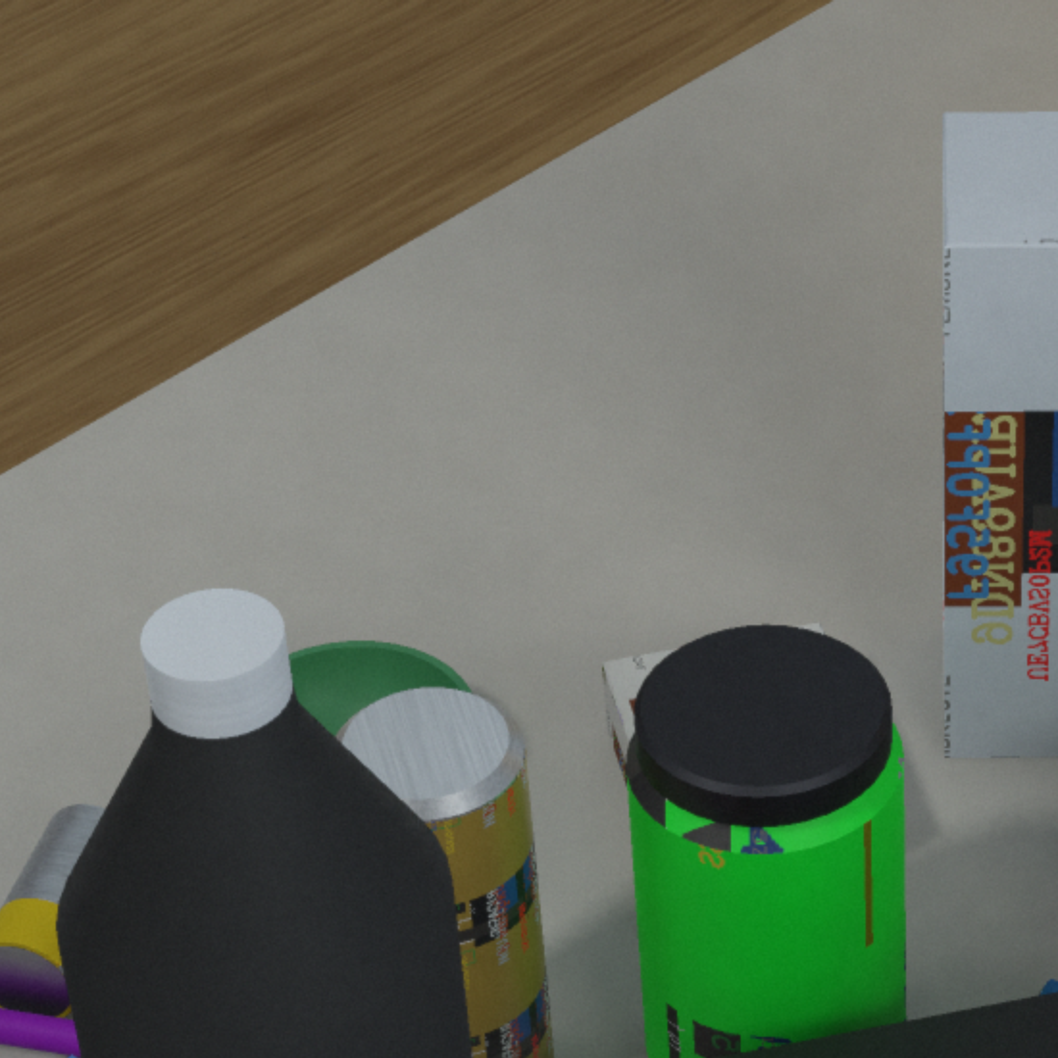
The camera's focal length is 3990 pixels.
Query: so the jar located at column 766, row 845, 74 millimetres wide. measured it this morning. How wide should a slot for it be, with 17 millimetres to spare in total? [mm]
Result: 91
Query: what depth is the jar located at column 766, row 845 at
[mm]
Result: 1075
